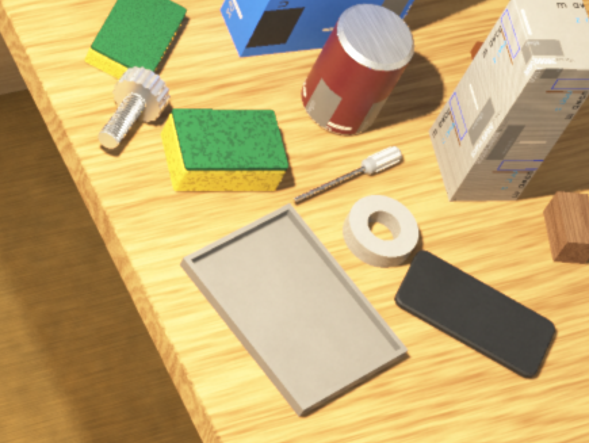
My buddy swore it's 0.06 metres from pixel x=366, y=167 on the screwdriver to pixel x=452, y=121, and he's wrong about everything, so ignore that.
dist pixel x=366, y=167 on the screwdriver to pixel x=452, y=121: 0.09 metres
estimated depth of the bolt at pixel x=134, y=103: 2.57 metres
